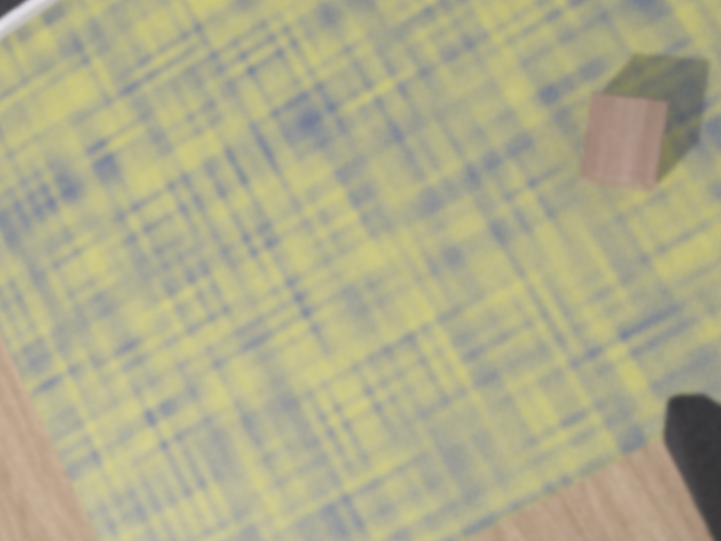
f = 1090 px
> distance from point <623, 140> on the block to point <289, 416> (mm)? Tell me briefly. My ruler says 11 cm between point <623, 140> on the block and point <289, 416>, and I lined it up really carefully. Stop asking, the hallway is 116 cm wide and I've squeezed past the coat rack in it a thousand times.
I get 110mm.
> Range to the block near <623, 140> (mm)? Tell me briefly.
Depth: 262mm.
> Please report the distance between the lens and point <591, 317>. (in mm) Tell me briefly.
278mm.
